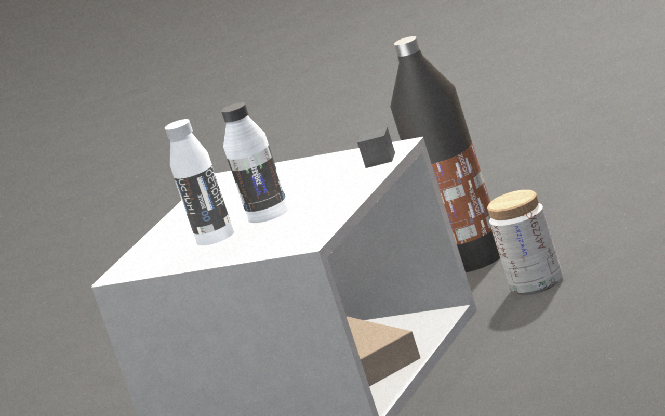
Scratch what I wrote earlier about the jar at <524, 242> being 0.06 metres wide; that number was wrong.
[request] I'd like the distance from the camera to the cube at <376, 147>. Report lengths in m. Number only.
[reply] 3.38
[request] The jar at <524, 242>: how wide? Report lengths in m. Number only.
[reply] 0.07
